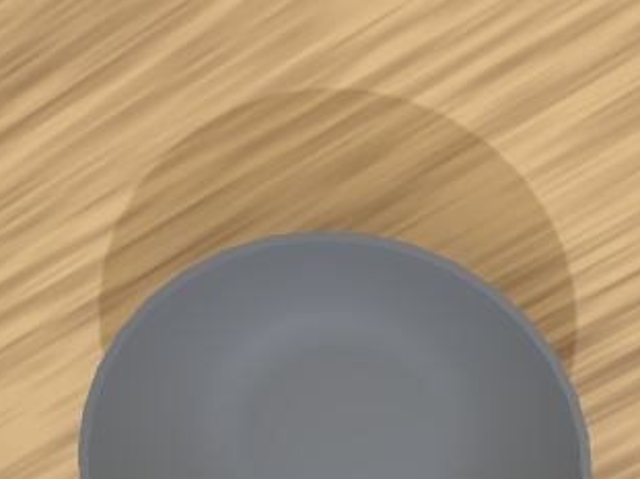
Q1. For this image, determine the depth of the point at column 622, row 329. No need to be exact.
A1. 0.25 m or so.

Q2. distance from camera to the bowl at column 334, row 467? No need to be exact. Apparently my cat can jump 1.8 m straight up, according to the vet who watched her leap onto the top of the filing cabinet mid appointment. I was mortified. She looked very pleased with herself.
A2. Roughly 0.27 m from the viewpoint.

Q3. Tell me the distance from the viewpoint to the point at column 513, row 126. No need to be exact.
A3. Depth: 0.25 m.

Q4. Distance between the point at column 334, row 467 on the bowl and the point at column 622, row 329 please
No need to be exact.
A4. Looks like 0.11 m.

